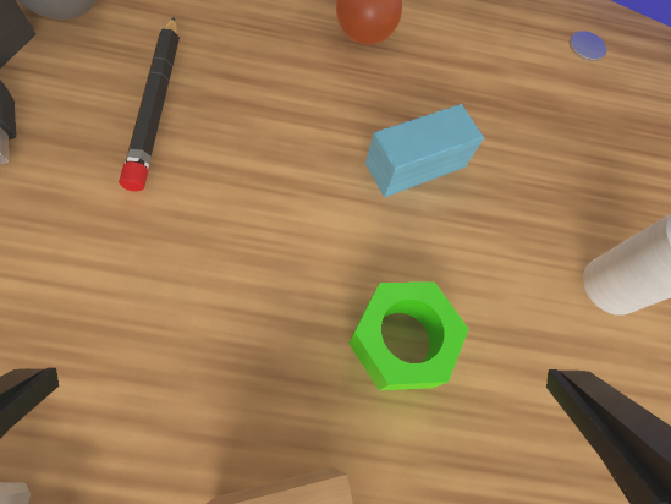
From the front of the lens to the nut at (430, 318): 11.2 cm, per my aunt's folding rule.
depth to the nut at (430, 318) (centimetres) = 11.2
